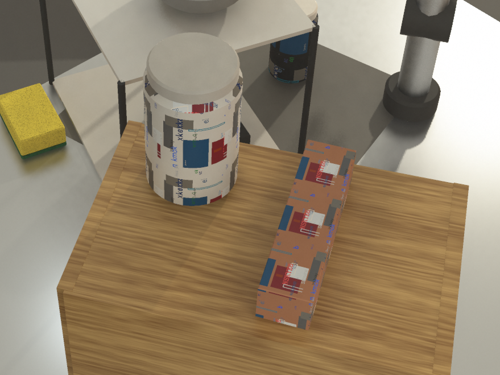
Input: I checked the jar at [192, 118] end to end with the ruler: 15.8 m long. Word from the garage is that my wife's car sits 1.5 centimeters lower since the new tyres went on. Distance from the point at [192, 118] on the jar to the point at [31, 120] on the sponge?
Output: About 56.3 centimeters
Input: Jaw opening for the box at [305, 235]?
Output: About 4.7 centimeters
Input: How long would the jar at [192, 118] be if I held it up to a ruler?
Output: Roughly 15.8 centimeters. The 15.8 m figure must have the wrong number or unit.
